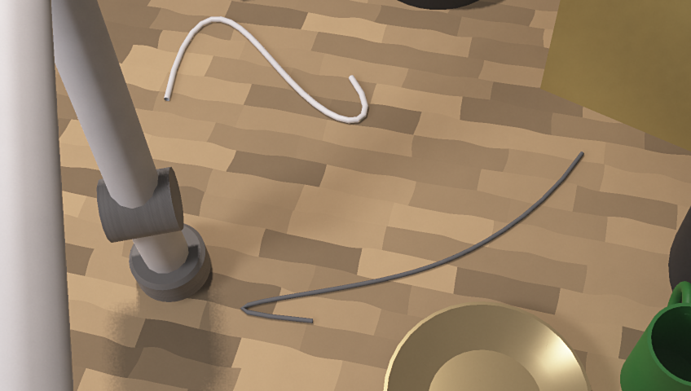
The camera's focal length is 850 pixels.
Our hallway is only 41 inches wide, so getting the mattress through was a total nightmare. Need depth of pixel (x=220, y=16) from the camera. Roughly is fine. 39 inches.
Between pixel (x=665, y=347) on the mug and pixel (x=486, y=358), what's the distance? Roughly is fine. 6 inches.
